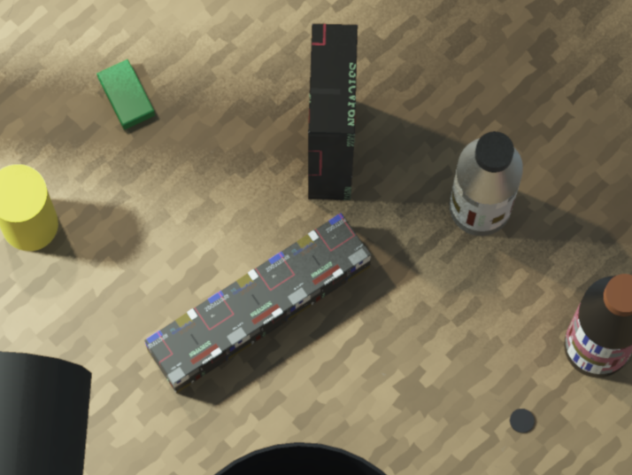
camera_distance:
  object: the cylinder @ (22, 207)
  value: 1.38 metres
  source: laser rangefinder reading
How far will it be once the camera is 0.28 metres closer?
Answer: Going by the figure you gave, it's 1.1 metres.
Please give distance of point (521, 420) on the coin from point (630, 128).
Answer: As the crow flies, point (521, 420) on the coin to point (630, 128) is 0.21 metres.
